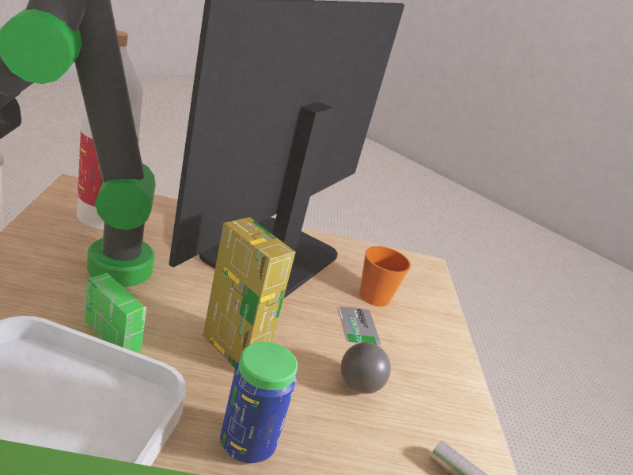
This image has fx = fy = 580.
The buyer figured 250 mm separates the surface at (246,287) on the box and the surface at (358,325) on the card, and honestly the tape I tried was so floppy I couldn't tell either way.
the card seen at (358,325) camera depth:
894 mm
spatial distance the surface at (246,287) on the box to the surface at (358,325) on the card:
259 mm
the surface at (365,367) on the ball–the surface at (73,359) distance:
357 mm
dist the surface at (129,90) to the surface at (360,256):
497 mm
